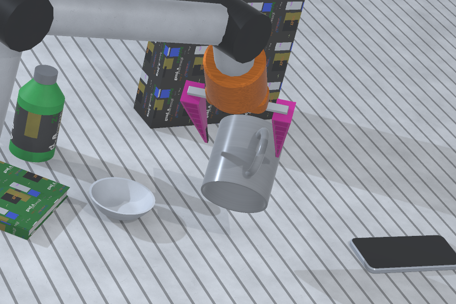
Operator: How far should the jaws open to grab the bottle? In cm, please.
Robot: about 6cm
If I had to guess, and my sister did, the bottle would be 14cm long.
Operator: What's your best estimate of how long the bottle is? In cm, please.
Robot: about 13cm
